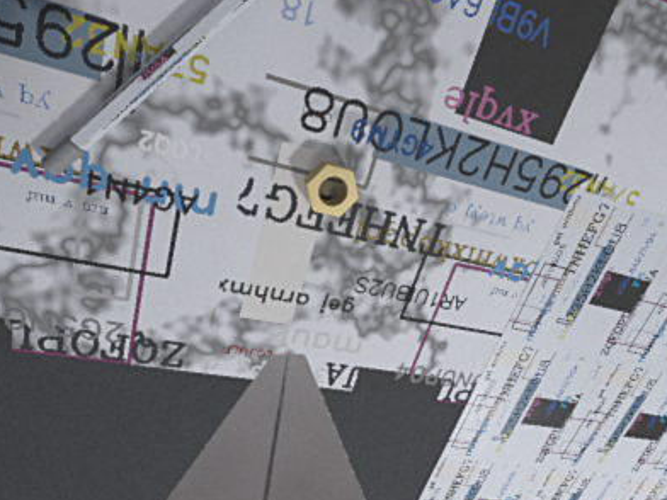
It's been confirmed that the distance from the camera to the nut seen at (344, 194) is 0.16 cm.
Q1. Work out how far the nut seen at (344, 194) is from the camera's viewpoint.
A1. About 18 cm, going by the photo. Is 0.16 cm a typo?

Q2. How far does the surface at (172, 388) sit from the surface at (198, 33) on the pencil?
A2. ~15 cm.

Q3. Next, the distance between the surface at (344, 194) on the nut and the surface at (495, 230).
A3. ~8 cm.

